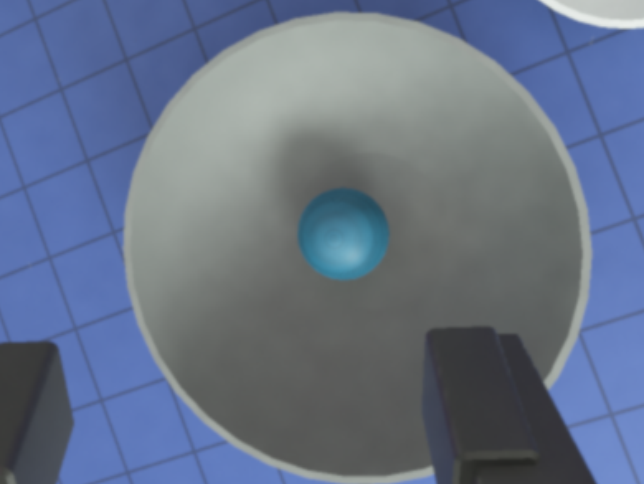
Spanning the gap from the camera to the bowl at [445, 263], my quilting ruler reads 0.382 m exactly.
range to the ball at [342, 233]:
0.35 m
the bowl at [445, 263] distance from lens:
0.382 m
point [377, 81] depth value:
0.359 m
